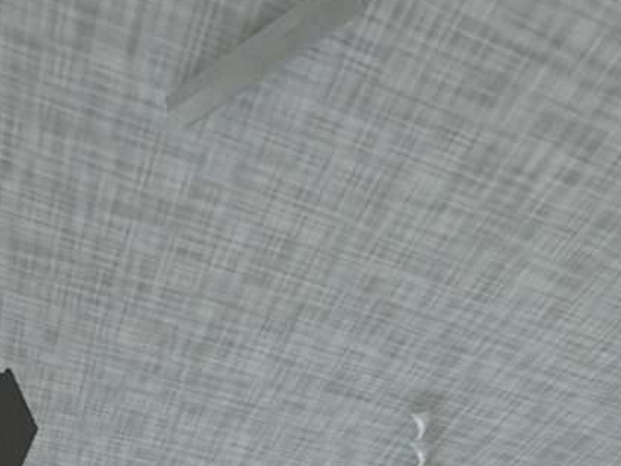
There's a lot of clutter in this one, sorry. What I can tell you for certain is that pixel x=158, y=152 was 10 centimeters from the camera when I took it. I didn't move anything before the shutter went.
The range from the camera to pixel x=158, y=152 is 10 centimeters.
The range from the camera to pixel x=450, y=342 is 12 centimeters.
